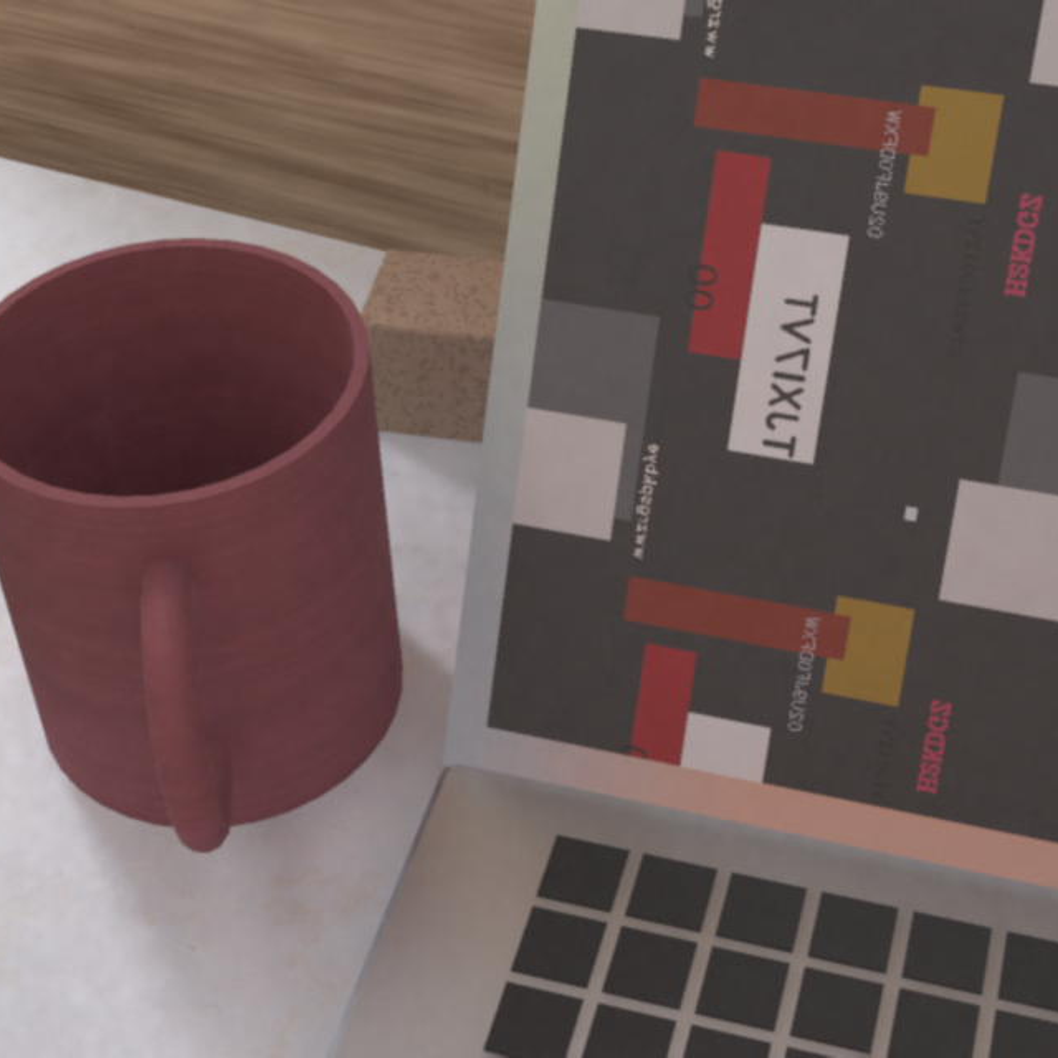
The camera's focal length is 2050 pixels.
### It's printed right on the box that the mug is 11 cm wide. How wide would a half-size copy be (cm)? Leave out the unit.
5.5

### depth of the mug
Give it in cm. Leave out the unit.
53.9

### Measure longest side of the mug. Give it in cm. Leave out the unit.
17.3

